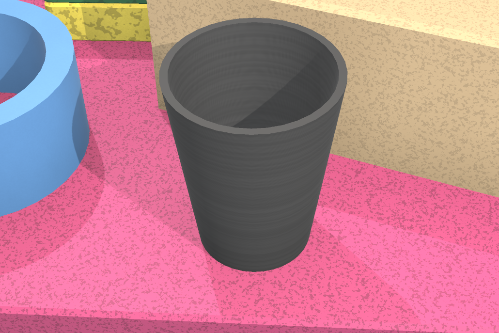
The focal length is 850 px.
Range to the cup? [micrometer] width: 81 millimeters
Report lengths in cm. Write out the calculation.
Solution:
Actual span = 8.1 cm, as given
Edges: (181, 163), (337, 121)
Span in pixels = √((337 − 181)² + (163 − 121)²) = 162 px
Depth = focal length × actual span / span in pixels = 850 × 8.1 / 162 = 42.5 cm
